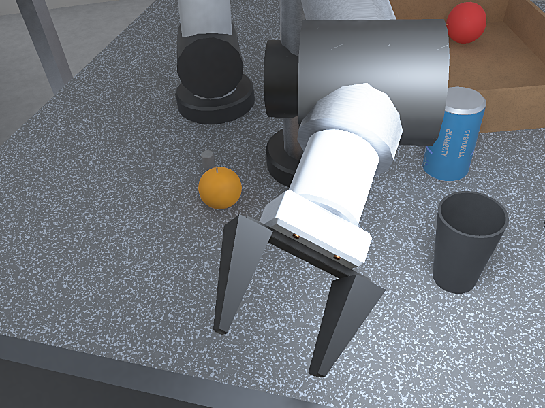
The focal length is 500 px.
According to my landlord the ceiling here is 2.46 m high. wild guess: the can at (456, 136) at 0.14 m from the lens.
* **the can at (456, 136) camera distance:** 0.67 m
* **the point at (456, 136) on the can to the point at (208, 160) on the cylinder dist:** 0.36 m
